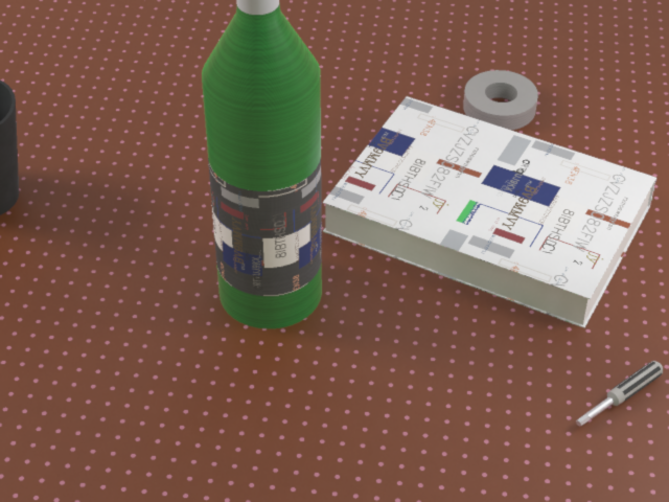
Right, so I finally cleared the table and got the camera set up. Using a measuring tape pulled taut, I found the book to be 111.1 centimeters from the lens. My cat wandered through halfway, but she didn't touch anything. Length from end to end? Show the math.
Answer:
Depth = 111.1 cm (from the question)
Opposite edges: (360, 156), (623, 253)
Apparent span = √((623 - 360)² + (253 - 156)²) = 280 px
Focal length ≈ 1380 px
Physical span = depth × apparent span / focal length = 111.1 × 280 / 1380 = 22.5 cm
